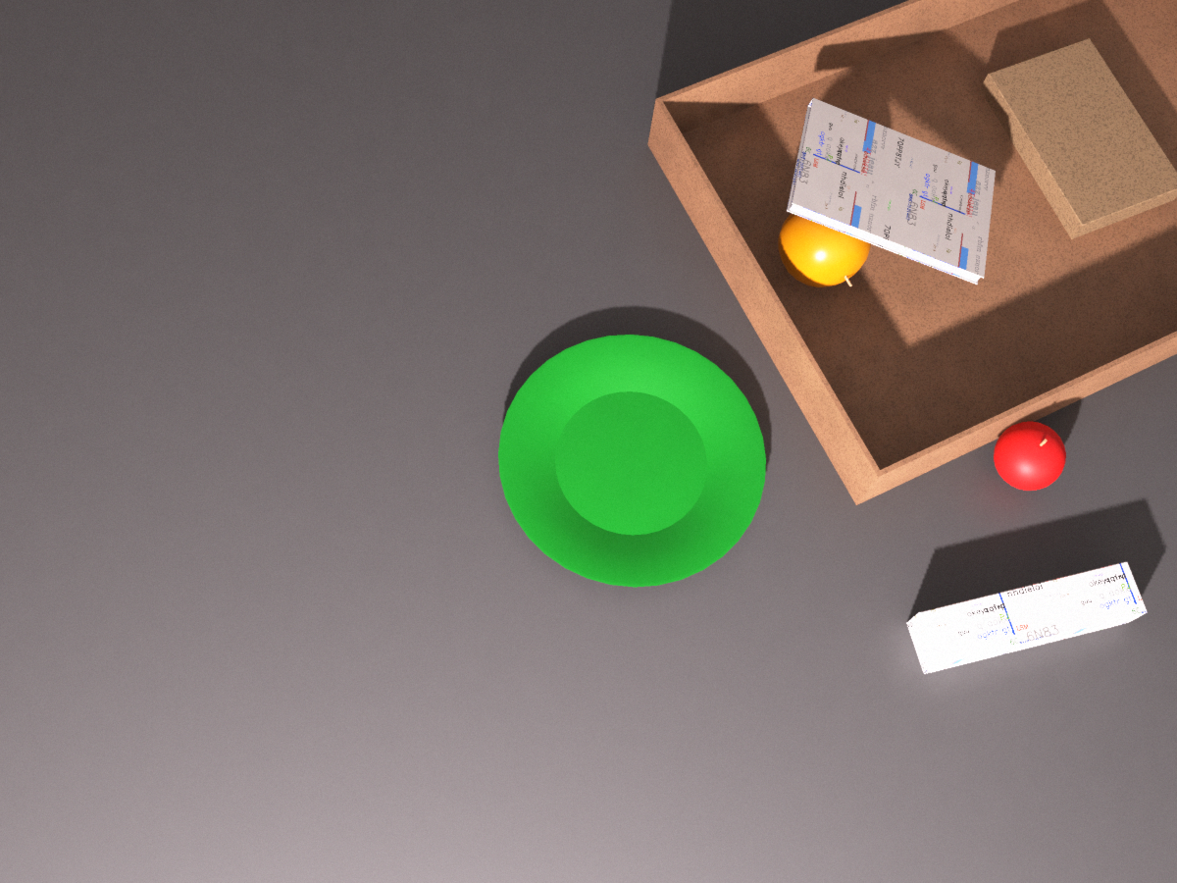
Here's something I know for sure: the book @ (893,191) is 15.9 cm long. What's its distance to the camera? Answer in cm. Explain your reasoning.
Physical size ≈ 15.9 cm (given)
Edge pixels: (798, 154), (989, 227)
Size in pixels = sqrt((989 - 798)^2 + (227 - 154)^2) = 204 px
Focal length ≈ 1390 px
Depth = focal length * physical size / size in pixels = 1390 * 15.9 / 204 = 108.3 cm
